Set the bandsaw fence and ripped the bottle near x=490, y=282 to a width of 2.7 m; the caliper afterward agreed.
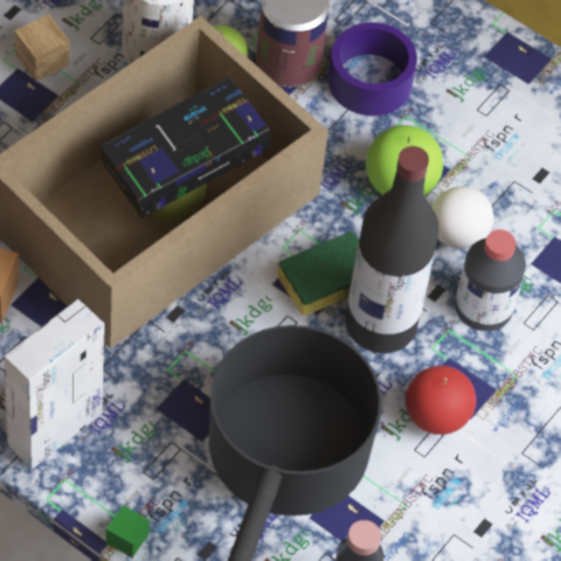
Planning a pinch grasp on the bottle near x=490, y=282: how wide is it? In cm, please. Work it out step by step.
2.7 m can't be right, so I'll go by the picture.
Depth ~ 261.6 cm
Opposite edges: (461, 272), (519, 287)
Size in the image = sqrt((519 - 461)**2 + (287 - 272)**2) = 60 px
Focal length ~ 2550 px
True size = depth * size in the image / focal length = 261.6 * 60 / 2550 = 6.2 cm
